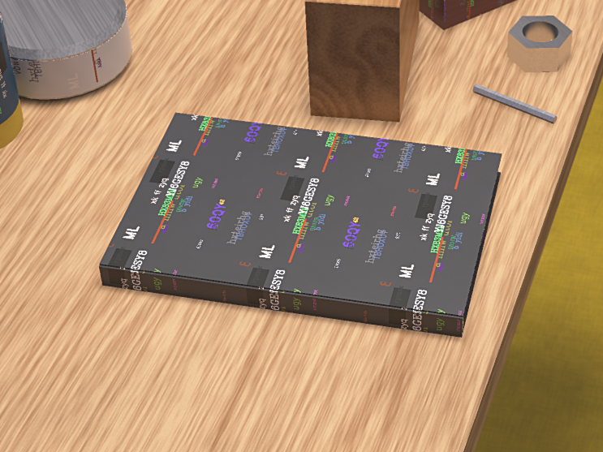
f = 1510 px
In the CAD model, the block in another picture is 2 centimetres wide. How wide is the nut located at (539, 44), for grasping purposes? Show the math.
Distance ~ 86.3 cm
Edges: (507, 43), (570, 43)
Size in the image = 570 - 507 = 63 px
True size = distance * size in the image / focal length = 86.3 * 63 / 1510 = 3.6 cm
